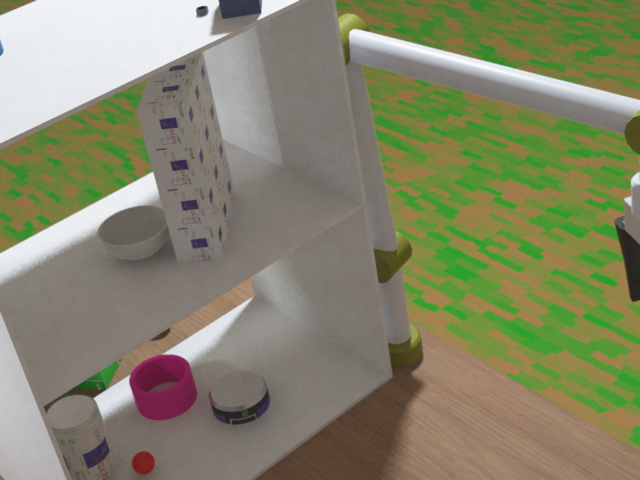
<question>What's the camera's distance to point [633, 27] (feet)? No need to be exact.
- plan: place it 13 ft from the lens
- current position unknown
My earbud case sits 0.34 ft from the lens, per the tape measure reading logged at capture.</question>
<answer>Relative to the camera, point [633, 27] sits at a depth of 14 ft.</answer>
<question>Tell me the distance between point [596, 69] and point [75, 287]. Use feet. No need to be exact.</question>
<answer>Between point [596, 69] and point [75, 287], the distance is 10 ft.</answer>
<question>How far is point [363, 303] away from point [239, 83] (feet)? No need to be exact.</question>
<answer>A string stretched from point [363, 303] to point [239, 83] would measure 1 ft.</answer>
